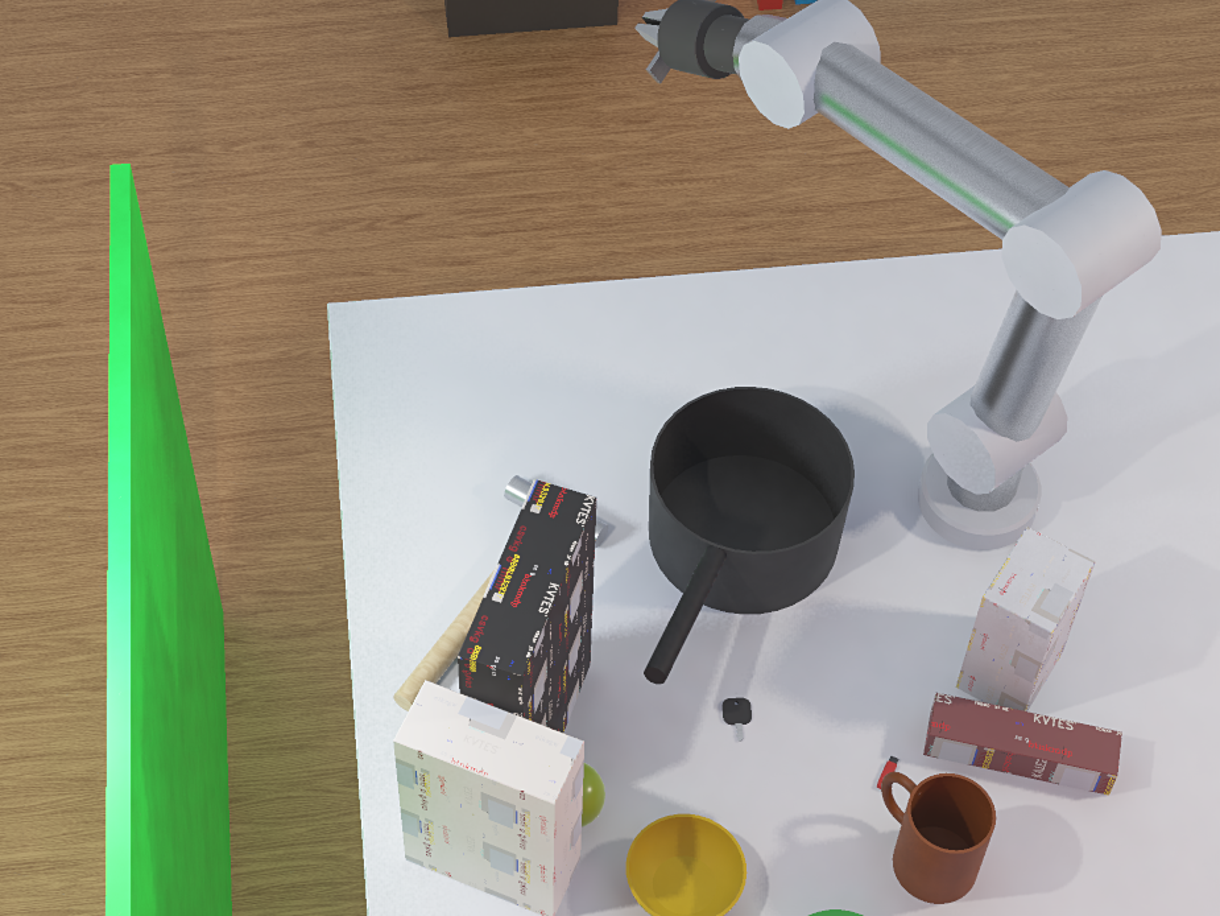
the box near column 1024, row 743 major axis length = 0.2 meters
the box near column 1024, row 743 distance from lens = 2.2 meters
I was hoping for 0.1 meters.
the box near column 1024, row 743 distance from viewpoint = 2.2 meters
